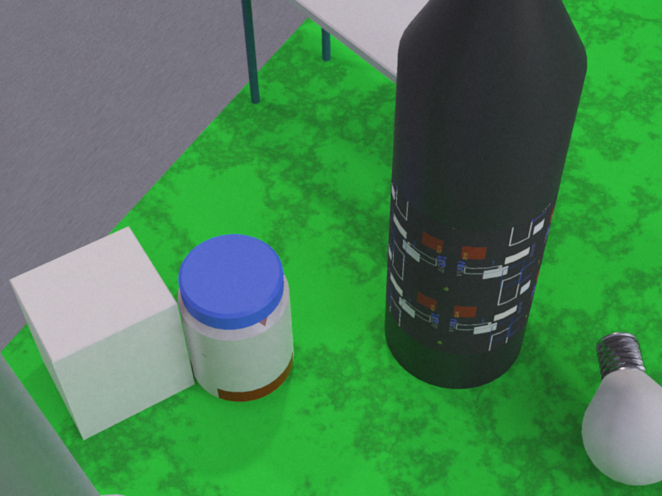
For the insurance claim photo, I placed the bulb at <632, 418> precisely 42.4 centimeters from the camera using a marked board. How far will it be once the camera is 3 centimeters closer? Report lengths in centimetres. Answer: That would be 39.4 centimeters.
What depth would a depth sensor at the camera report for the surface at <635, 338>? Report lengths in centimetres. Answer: The depth is 46.3 centimeters.
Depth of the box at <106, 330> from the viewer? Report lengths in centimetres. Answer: 42.4 centimeters.
